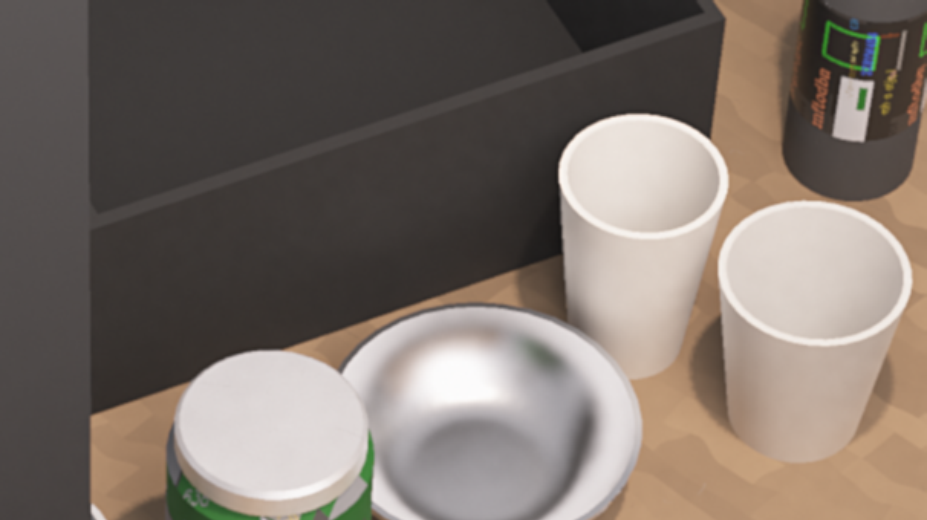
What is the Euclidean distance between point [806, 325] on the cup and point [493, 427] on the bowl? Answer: Approx. 0.14 m.
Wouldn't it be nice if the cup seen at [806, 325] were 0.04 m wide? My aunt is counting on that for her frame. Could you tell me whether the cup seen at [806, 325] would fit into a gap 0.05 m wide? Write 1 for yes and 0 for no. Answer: 0
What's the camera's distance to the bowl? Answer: Approx. 2.24 m.
